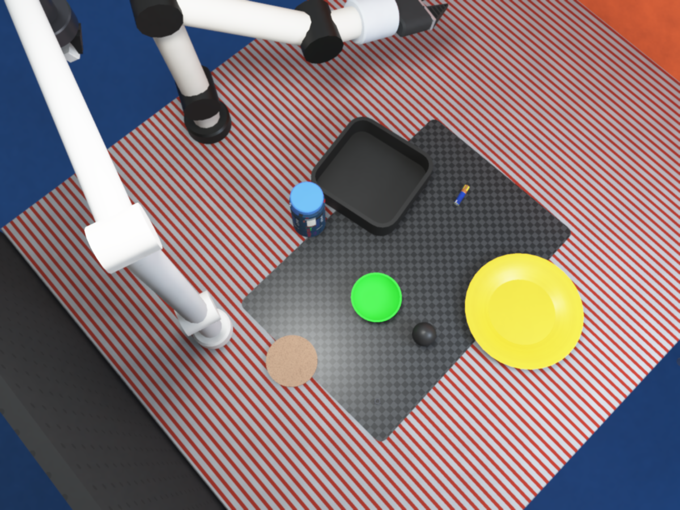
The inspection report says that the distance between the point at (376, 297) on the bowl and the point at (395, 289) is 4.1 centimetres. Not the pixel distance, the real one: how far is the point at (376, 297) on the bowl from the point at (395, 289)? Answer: It's 4.1 centimetres, as stated.
